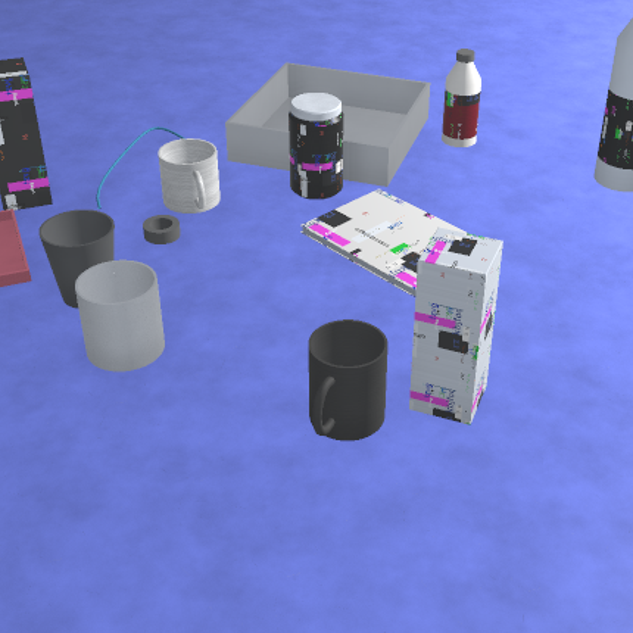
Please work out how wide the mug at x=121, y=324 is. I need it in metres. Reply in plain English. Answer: Around 0.088 meters across.
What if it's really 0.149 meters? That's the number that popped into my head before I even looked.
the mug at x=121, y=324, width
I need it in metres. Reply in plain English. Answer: I'd say 0.088 meters.
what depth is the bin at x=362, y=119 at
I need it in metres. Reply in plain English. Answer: It's 1.738 meters away.
